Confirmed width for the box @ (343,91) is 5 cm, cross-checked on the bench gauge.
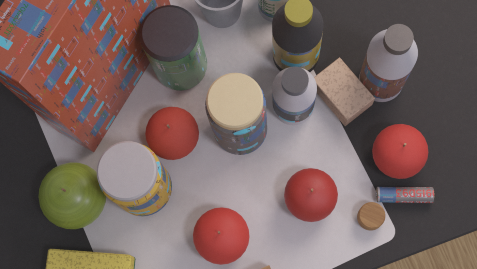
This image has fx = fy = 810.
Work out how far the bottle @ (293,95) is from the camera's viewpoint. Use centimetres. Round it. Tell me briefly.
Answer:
The bottle @ (293,95) sits 93 cm from the camera.
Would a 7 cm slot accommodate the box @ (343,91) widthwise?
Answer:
yes
